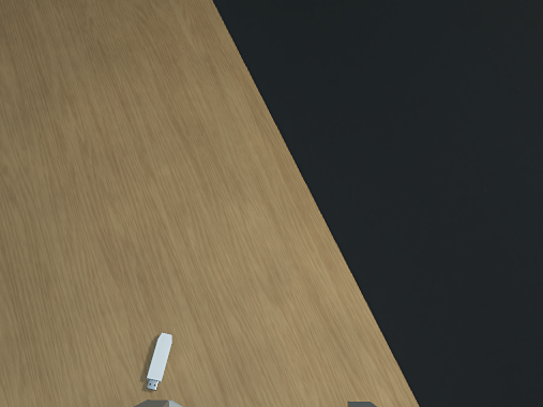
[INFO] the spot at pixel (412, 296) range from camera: 38 inches.
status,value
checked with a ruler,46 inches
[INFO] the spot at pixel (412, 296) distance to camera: 46 inches.
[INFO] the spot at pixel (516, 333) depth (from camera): 36 inches.
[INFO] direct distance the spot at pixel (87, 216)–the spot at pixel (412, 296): 31 inches.
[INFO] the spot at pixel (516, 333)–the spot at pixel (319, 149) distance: 26 inches.
